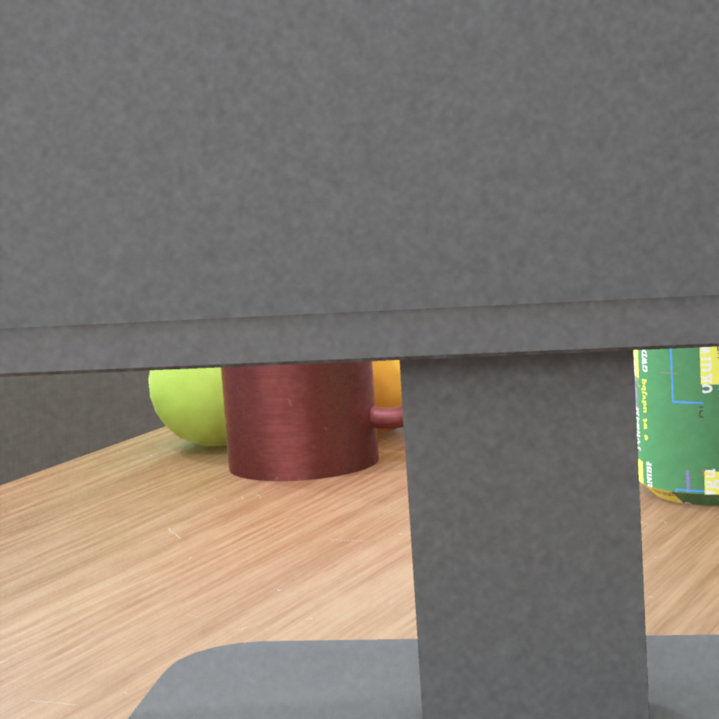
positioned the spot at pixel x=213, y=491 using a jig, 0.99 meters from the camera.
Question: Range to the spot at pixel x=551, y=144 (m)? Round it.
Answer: ~0.5 meters.

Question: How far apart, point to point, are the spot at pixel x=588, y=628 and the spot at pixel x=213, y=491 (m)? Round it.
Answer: ~0.48 meters.

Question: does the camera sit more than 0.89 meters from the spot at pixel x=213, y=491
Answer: Yes.

